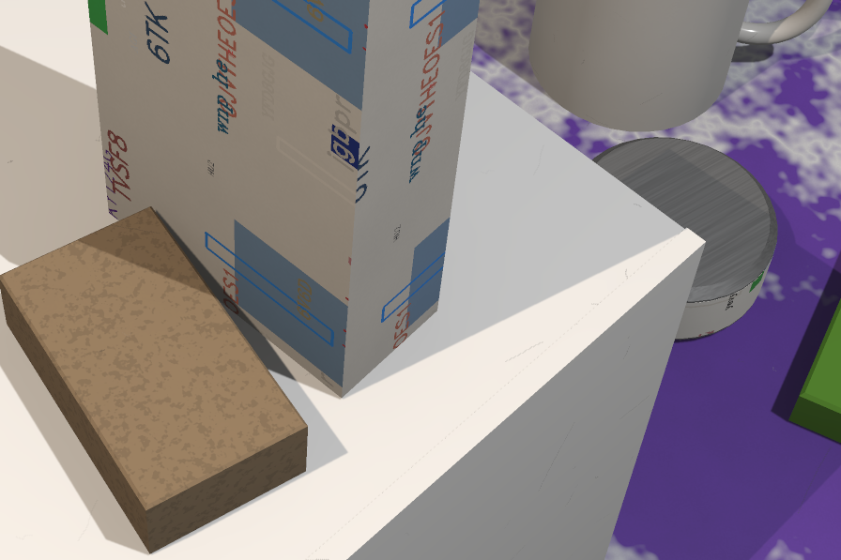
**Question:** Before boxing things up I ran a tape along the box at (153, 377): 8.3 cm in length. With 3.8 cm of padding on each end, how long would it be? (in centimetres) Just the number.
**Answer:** 15.9

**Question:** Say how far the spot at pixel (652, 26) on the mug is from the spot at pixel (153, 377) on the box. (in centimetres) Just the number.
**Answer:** 37.9

